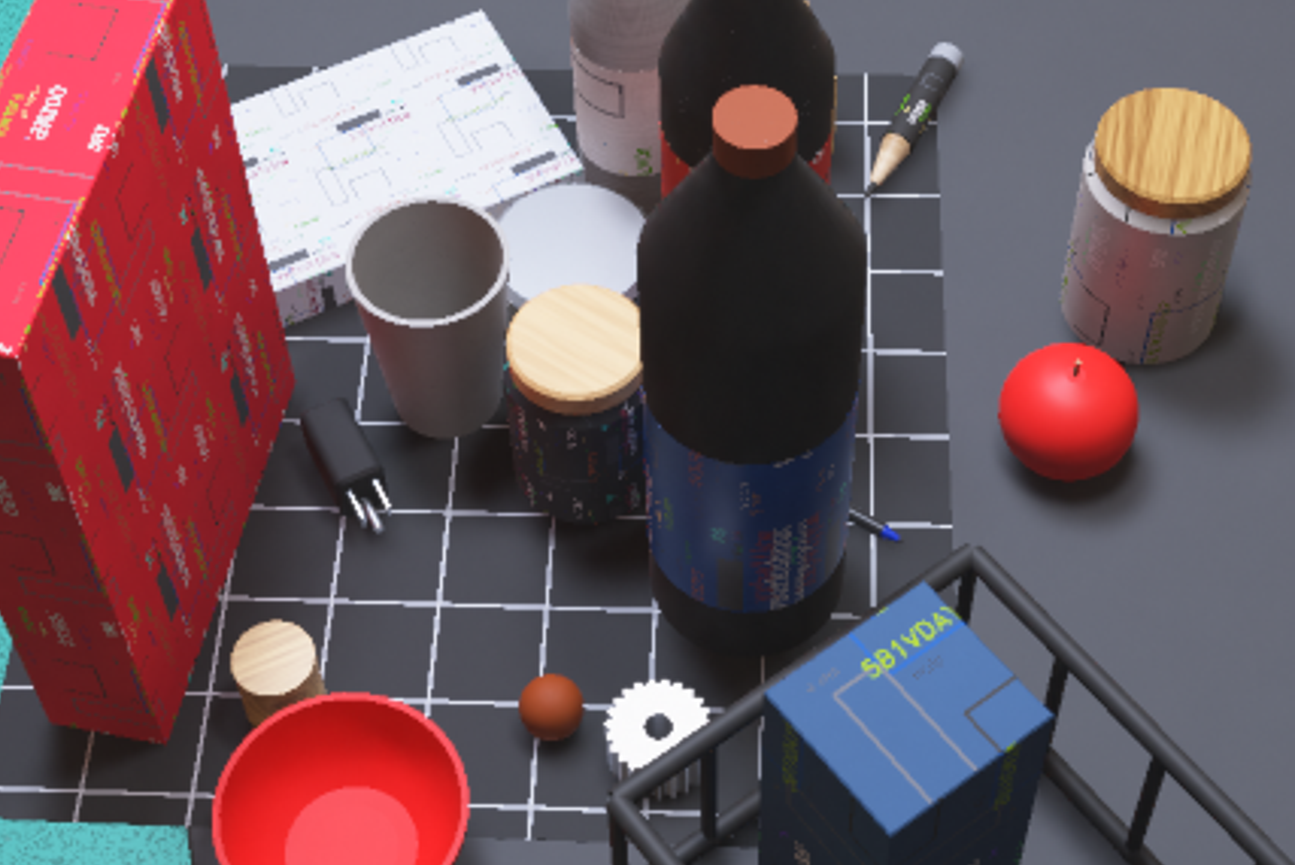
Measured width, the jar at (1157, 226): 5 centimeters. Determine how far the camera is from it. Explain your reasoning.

Physical size ≈ 5.0 cm (given)
Edge pixels: (1079, 207), (1232, 245)
Apparent size = √((1232 - 1079)² + (245 - 207)²) = 158 px
Focal length ≈ 2450 px
Distance from the camera = focal length · physical size / apparent size = 2450 · 5.0 / 158 = 77.5 cm
